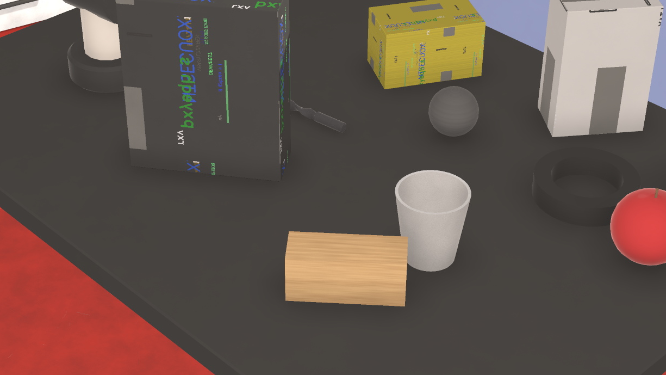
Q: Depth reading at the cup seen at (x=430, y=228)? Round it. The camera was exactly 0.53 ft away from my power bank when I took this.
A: approx. 4 ft
